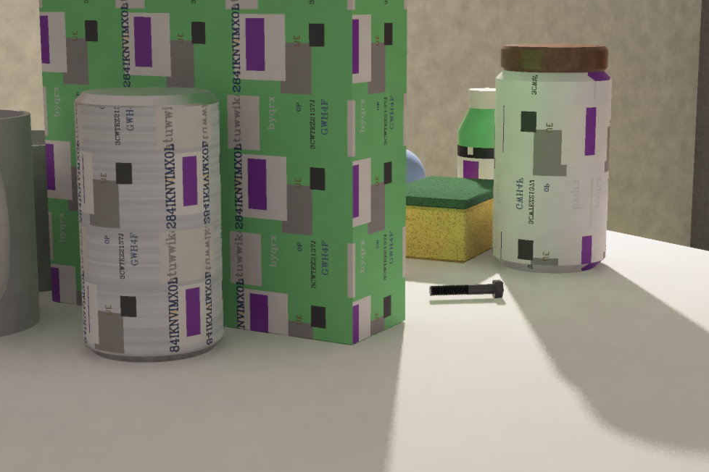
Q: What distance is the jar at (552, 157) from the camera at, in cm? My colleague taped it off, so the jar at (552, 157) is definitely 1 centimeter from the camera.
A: I think there's been a mix-up: it looks like 77.1 centimeters, not 1 centimeter.
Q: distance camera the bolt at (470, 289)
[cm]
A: 72.1 centimeters.
